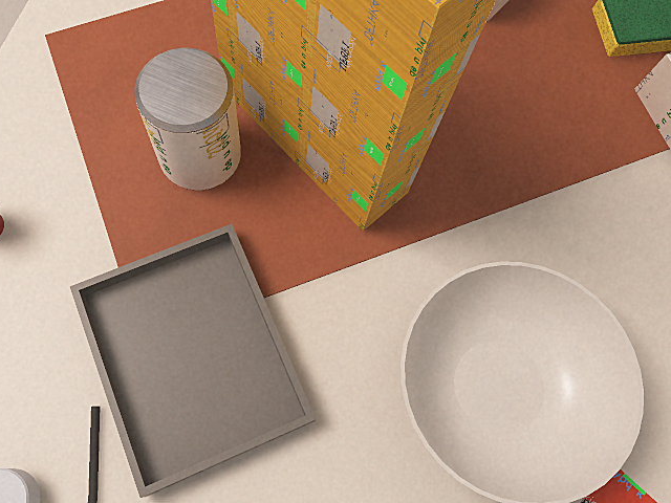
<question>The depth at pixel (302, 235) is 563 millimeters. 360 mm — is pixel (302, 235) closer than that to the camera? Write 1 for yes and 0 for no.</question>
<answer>0</answer>
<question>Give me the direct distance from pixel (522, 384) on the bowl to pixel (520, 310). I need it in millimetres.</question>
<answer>59 mm</answer>
